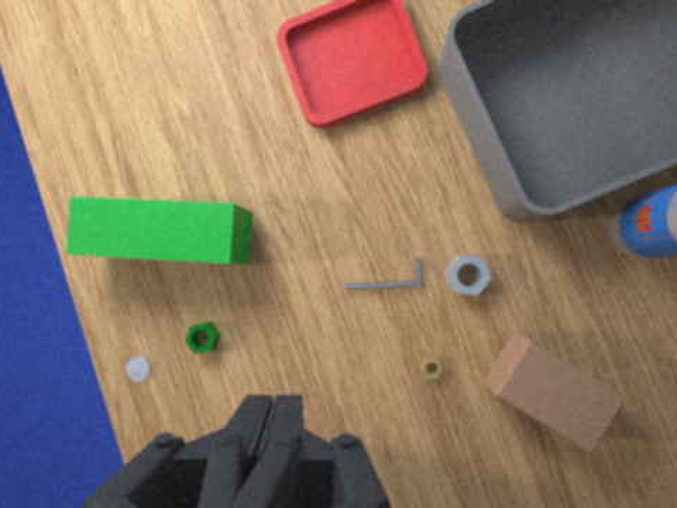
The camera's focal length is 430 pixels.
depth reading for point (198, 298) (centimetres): 40.1
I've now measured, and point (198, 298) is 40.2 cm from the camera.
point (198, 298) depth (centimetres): 40.2
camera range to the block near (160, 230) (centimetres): 35.3
